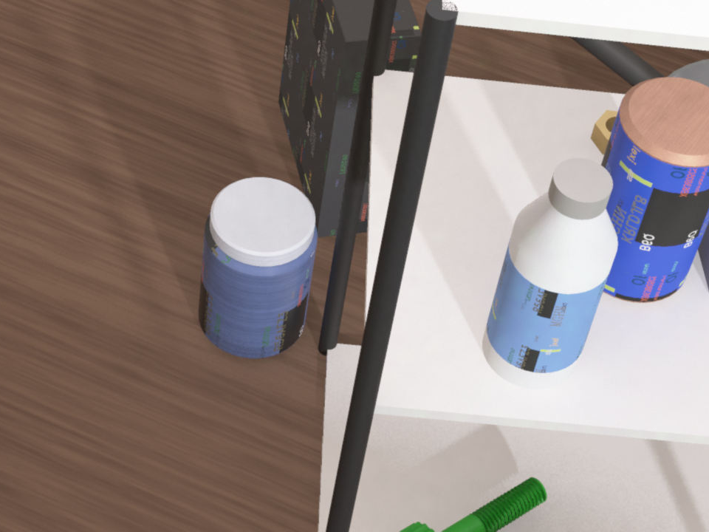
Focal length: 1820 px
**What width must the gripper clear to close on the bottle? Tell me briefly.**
Probably around 5.3 cm.

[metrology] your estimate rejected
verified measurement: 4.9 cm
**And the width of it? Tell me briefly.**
4.9 cm wide.

